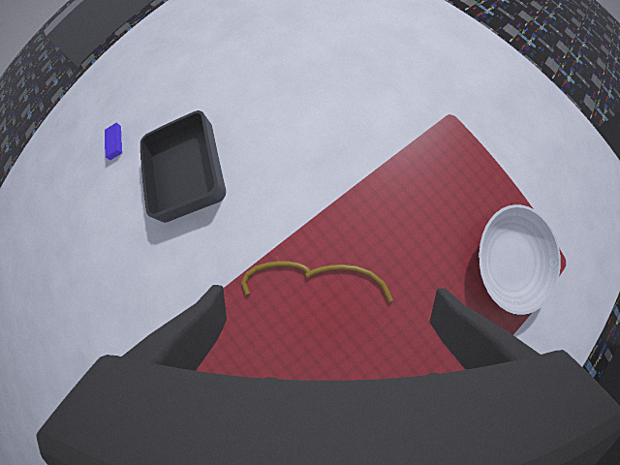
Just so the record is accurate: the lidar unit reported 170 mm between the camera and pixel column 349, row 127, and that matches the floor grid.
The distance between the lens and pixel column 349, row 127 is 170 mm.
